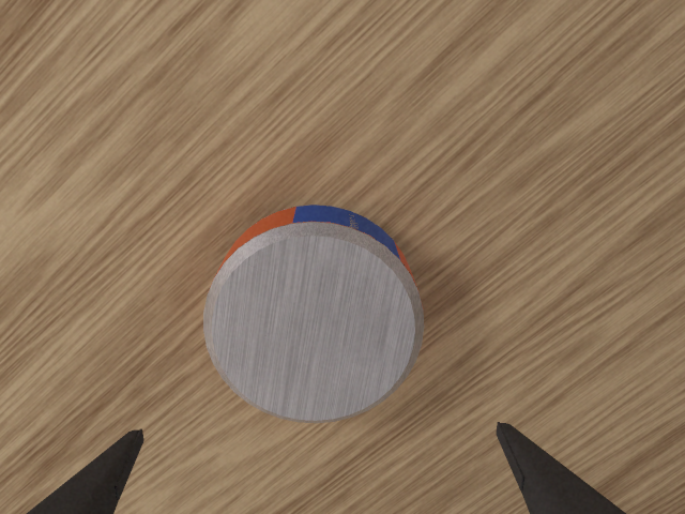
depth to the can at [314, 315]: 22.1 cm
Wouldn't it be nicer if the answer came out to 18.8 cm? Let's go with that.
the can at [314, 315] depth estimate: 22.1 cm
